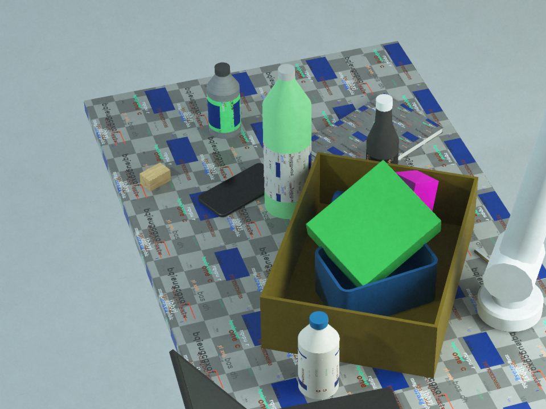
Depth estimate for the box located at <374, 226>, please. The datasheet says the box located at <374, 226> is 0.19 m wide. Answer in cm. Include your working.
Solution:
Actual size = 19.0 cm (from the question)
Opposite edges: (333, 261), (414, 193)
Size in pixels = √((414 - 333)² + (261 - 193)²) = 106 px
Focal length ≈ 1630 px
Distance = focal length × actual size / size in pixels = 1630 × 19.0 / 106 = 292.2 cm
